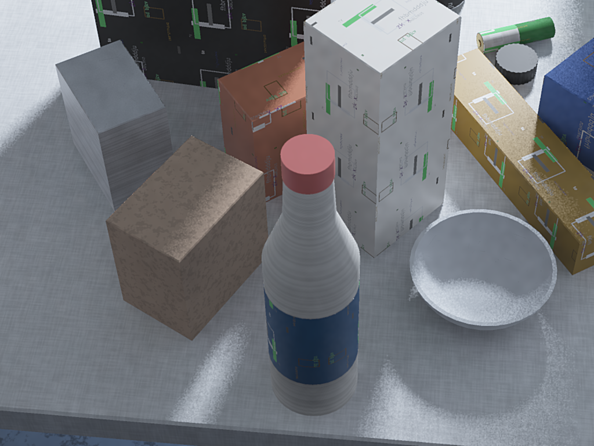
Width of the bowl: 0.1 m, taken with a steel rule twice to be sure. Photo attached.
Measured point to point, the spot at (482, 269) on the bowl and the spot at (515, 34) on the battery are 0.24 m apart.
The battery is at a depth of 1.04 m.
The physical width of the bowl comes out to 0.1 m.
